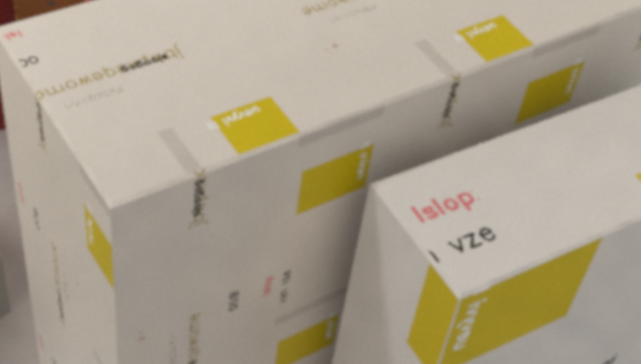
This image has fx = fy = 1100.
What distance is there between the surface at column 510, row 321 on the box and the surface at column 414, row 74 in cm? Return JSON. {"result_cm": 6.1}
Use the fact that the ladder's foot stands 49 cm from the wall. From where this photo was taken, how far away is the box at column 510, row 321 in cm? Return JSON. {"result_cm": 25.2}
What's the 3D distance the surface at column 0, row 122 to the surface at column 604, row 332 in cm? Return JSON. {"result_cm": 29.8}
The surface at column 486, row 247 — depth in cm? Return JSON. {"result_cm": 23.9}
